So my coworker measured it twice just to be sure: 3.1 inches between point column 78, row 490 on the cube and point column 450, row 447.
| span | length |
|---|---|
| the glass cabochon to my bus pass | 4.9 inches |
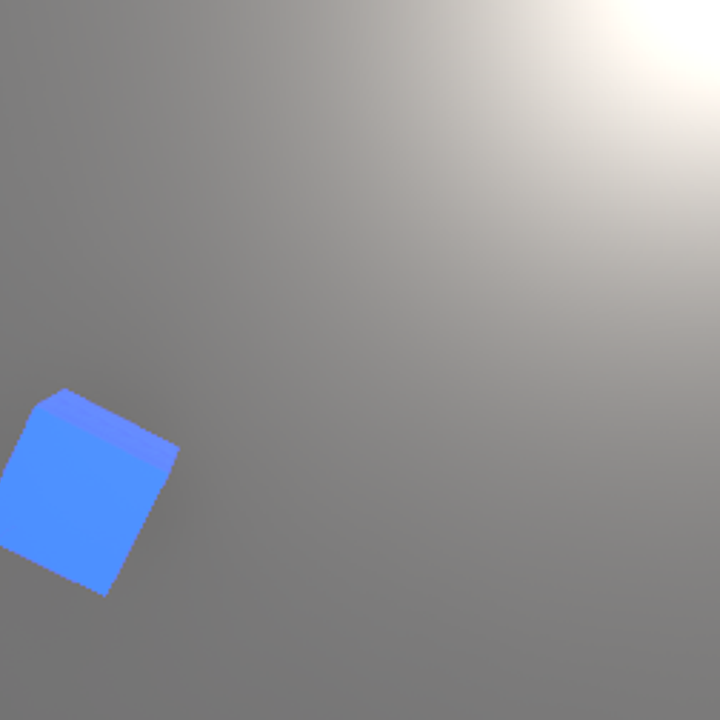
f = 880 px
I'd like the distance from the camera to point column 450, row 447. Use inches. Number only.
7.5
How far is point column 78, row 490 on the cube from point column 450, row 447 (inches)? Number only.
3.1
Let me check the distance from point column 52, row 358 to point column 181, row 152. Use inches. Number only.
1.9
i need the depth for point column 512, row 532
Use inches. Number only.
7.7
